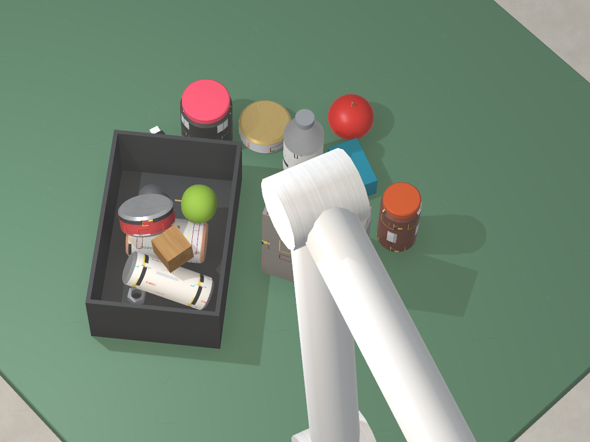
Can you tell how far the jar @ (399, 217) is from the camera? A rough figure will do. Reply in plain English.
2.9 m from the camera.

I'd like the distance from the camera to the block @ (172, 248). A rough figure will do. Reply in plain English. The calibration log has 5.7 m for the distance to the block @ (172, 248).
I'll go with the given 5.7 m.

